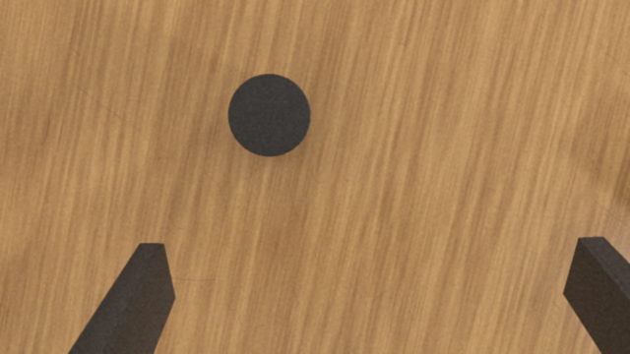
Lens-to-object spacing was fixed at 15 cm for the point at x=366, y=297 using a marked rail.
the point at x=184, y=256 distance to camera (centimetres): 15
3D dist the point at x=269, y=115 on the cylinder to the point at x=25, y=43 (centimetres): 9
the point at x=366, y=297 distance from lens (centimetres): 15
